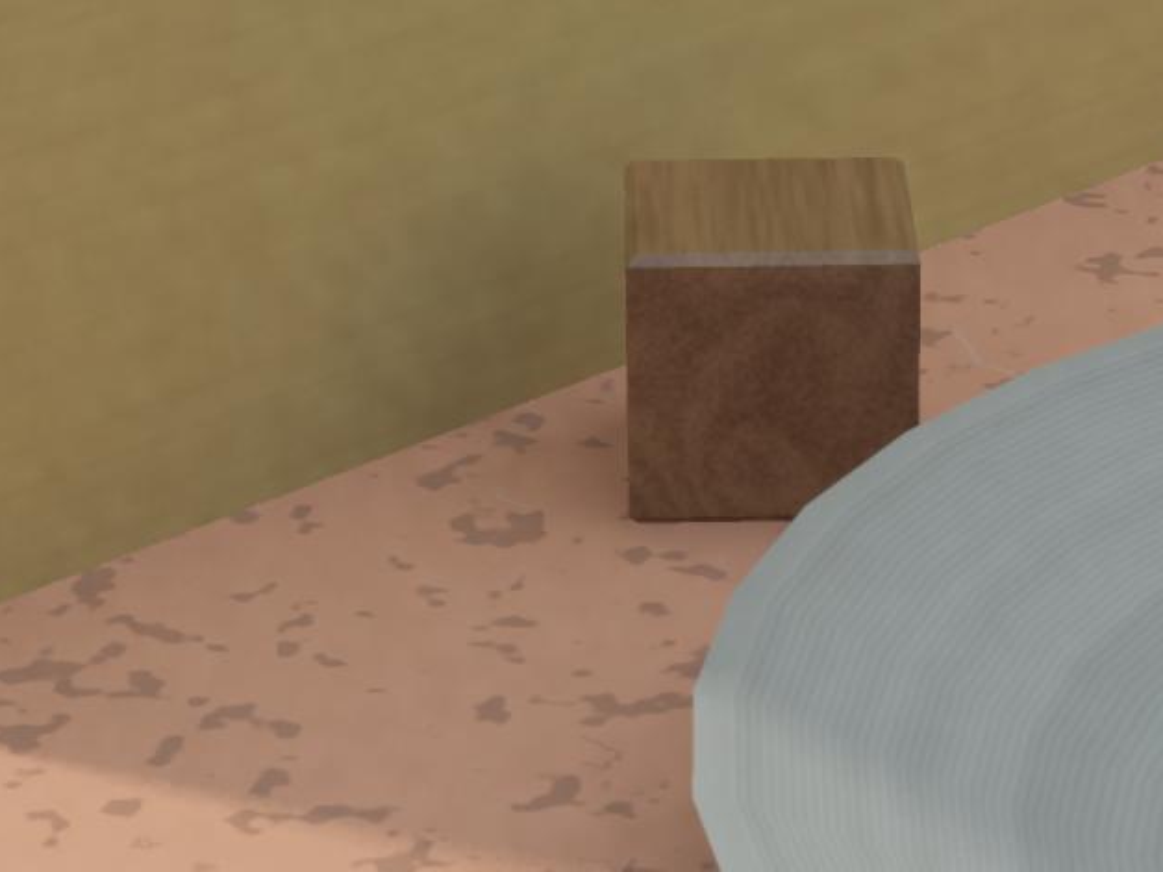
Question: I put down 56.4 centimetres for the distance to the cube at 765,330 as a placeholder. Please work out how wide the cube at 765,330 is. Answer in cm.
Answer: 3 cm

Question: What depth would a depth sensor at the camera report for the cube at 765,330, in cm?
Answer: 50.8 cm

